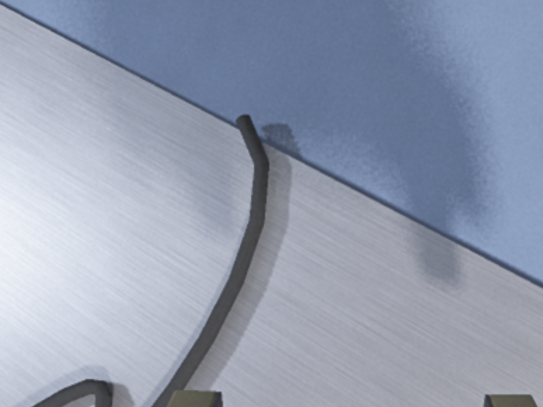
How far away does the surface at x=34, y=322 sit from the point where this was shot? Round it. 0.2 meters
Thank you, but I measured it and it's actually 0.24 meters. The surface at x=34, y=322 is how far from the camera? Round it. 0.24 meters
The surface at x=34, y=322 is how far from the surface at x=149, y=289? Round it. 0.05 meters
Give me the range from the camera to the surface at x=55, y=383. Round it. 0.23 meters
